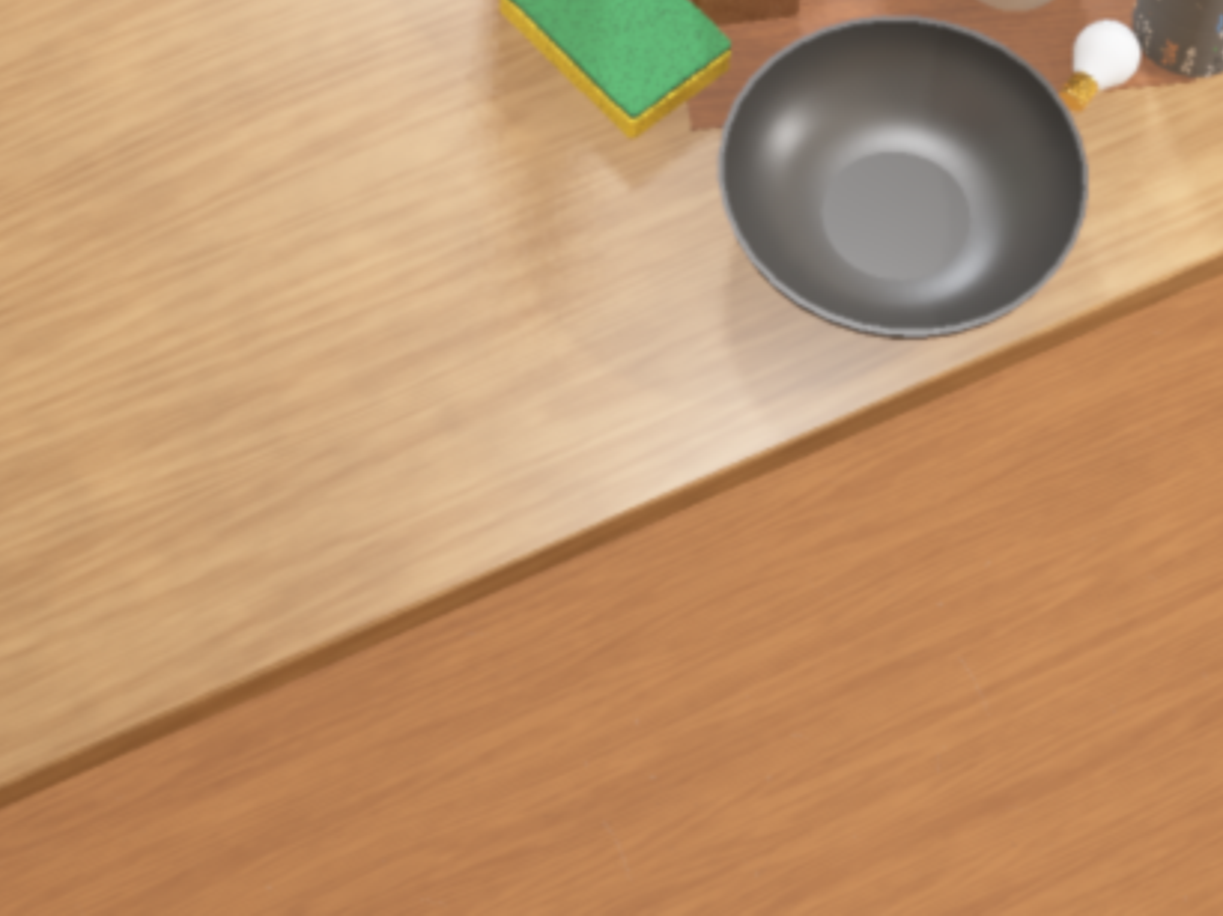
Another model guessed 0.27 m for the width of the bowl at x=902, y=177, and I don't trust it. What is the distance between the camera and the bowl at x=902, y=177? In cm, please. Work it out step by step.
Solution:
Physical size ≈ 19.7 cm
Edges: (720, 177), (1087, 177)
Size in pixels = 1087 - 720 = 367 px
Focal length ≈ 3920 px
Distance = focal length × physical size / size in pixels = 3920 × 19.7 / 367 = 210.4 cm
